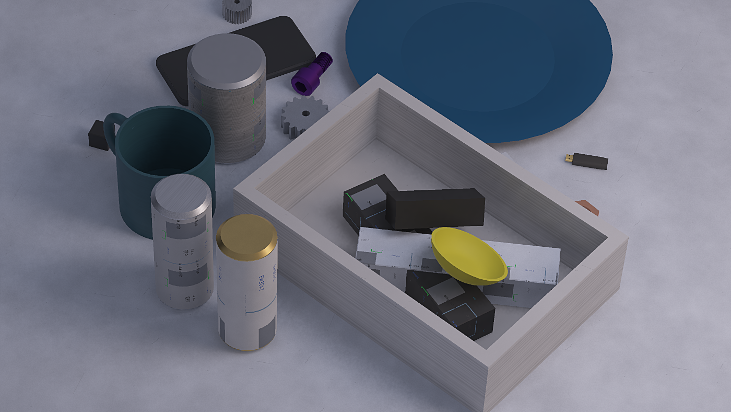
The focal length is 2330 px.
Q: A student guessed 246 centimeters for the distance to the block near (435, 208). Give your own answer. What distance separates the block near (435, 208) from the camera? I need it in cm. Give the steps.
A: Real span ≈ 9.1 cm
Edges: (386, 210), (484, 206)
Span in the image = sqrt((484 - 386)^2 + (210 - 206)^2) = 98 px
Depth = focal length * real span / span in the image = 2330 * 9.1 / 98 = 216.4 cm
